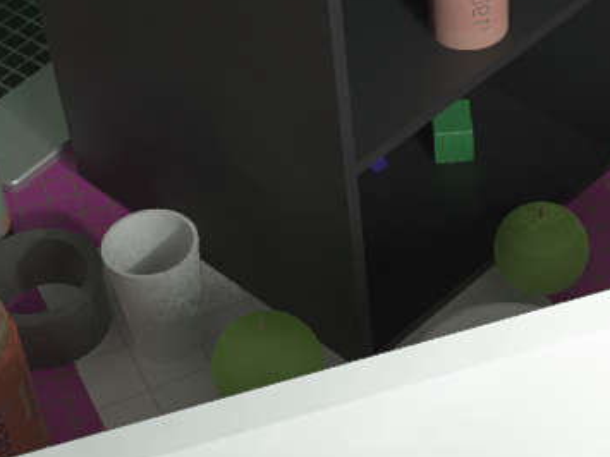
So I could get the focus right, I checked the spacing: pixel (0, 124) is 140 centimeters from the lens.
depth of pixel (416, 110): 110.8 centimeters
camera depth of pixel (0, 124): 140 centimeters
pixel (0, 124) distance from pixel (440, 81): 41.9 centimeters
